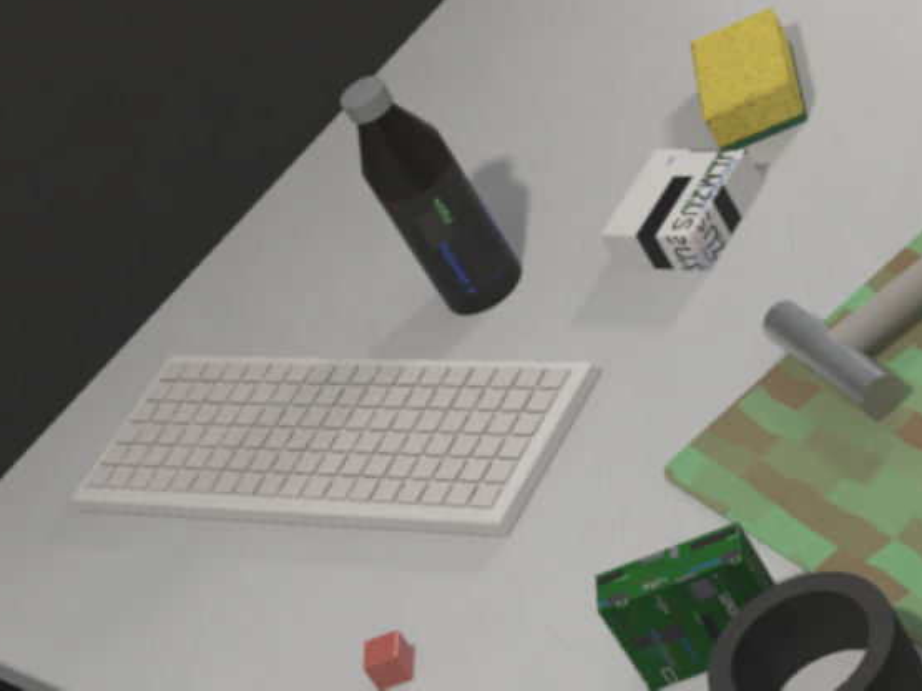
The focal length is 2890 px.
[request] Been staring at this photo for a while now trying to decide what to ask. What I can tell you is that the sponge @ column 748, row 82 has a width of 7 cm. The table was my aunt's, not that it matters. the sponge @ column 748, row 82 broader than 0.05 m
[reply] Yes
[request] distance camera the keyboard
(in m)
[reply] 1.89 m
